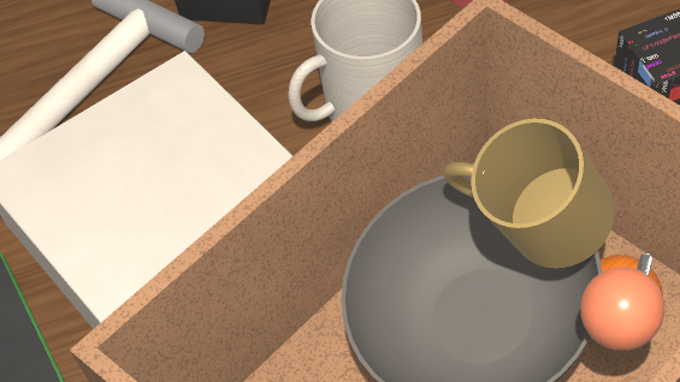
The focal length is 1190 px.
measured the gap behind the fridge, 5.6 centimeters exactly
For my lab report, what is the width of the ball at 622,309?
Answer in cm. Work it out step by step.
Depth ~ 79.0 cm
Endpoints: (580, 308), (663, 308)
Size in pixels = 663 - 580 = 83 px
Real size = depth * size in pixels / focal length = 79.0 * 83 / 1190 = 5.5 cm
